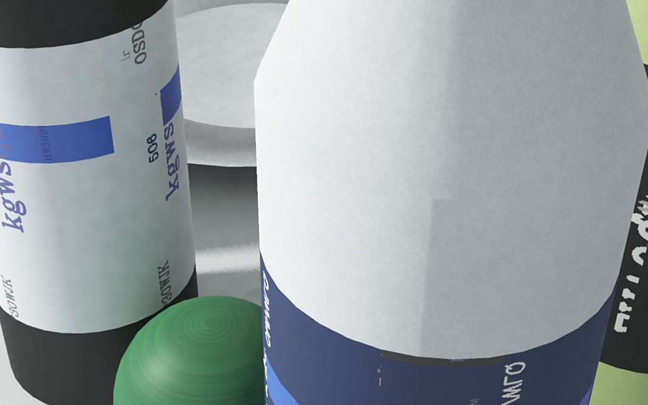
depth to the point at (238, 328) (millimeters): 314
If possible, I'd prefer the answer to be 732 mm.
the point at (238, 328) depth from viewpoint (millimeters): 314
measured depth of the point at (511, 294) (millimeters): 178
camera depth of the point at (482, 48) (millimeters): 159
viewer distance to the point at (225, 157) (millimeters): 483
